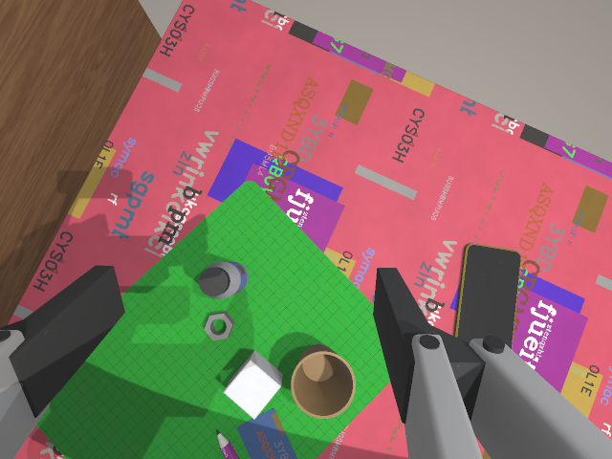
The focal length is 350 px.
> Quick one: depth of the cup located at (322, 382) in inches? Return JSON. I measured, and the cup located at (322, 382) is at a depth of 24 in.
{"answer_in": 24}
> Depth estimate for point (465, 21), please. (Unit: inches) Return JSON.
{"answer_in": 71}
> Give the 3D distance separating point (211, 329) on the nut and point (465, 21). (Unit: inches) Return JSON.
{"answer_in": 79}
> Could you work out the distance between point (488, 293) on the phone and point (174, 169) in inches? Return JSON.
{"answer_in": 25}
